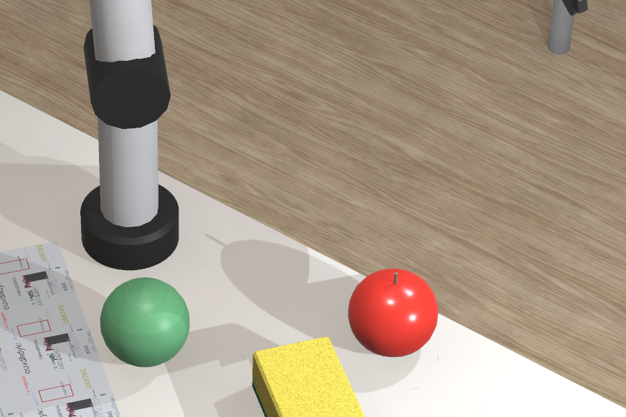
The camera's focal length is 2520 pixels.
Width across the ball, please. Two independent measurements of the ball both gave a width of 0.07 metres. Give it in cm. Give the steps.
True size = 7.0 cm (from the question)
Answer: 7.0 cm
